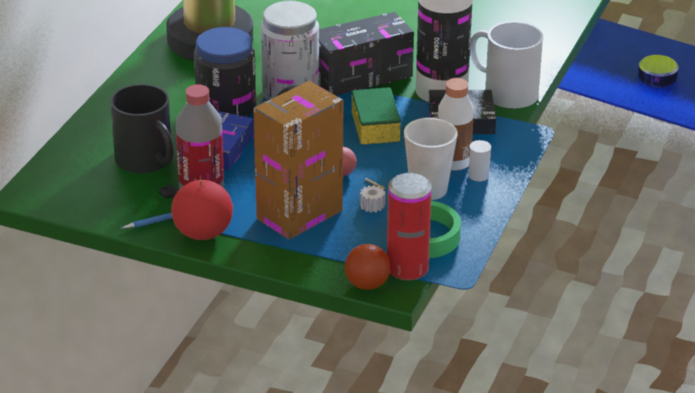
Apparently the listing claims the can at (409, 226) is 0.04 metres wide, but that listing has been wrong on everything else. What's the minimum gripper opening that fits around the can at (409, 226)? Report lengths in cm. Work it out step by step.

Depth ≈ 246.5 cm
Edges: (388, 226), (429, 227)
Span in the image = sqrt((429 - 388)^2 + (227 - 226)^2) = 41 px
Focal length ≈ 1990 px
Physical span = depth * span in the image / focal length = 246.5 * 41 / 1990 = 5.1 cm
